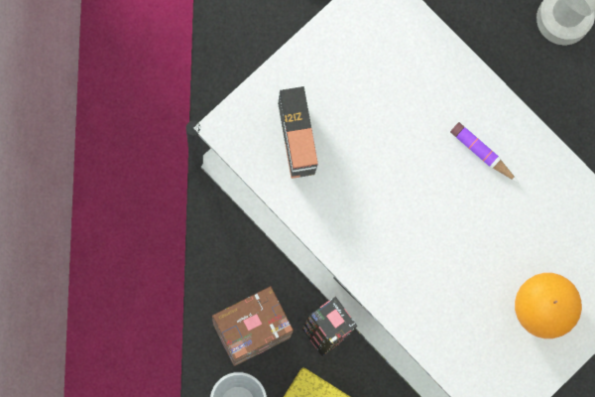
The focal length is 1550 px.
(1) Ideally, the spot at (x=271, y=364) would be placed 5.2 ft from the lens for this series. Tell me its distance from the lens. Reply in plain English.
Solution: The spot at (x=271, y=364) has a depth from the camera of 6.4 ft.
